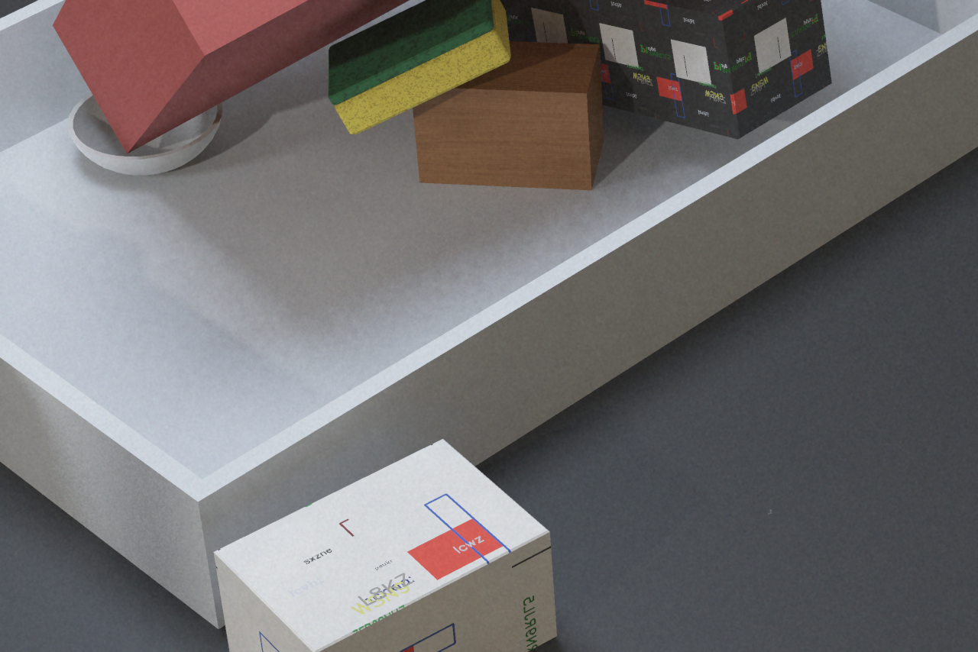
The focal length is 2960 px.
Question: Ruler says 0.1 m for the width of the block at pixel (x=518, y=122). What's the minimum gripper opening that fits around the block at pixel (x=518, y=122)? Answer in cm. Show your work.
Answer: Actual size = 10.0 cm (as stated)
No estimate is needed, so the answer is 10.0 cm.
